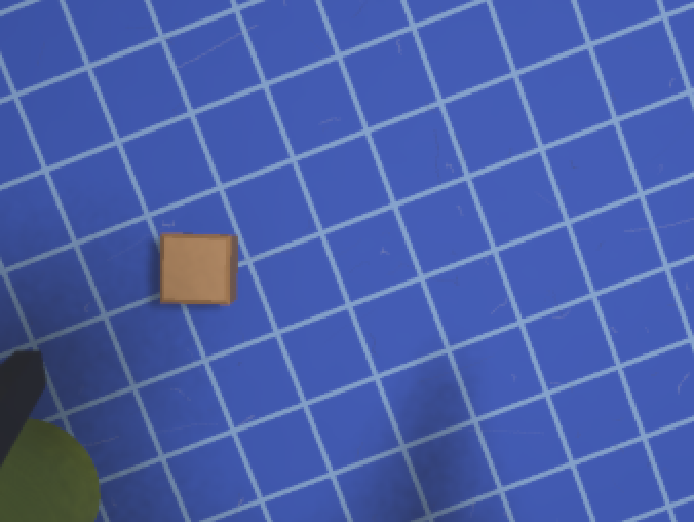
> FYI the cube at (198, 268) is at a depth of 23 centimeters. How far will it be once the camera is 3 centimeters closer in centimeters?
20 centimeters
